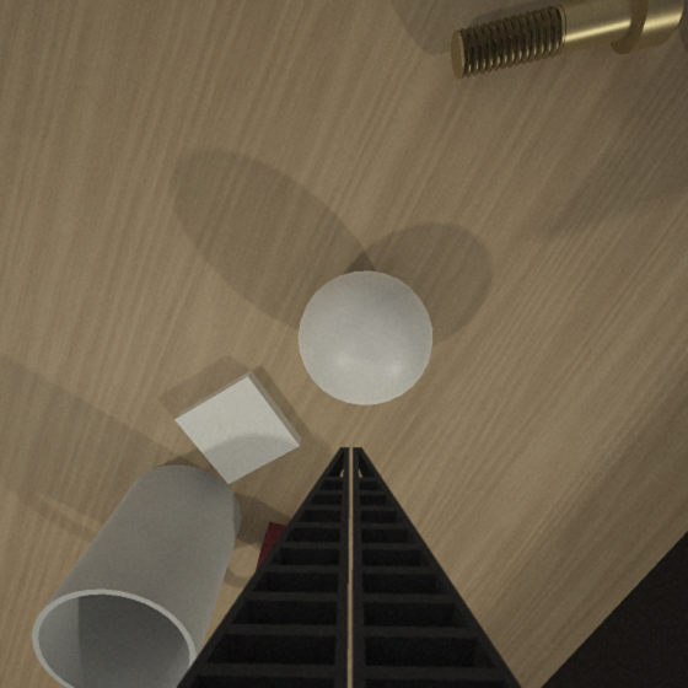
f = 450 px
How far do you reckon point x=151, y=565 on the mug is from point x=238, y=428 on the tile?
8.5 centimetres.
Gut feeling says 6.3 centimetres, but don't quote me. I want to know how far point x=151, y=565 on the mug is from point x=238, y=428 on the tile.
8.5 centimetres.
